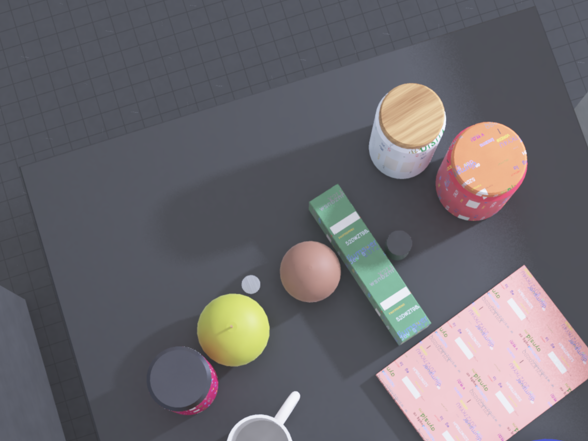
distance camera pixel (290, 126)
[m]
1.52
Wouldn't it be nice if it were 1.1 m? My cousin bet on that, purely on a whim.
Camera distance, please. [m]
1.52
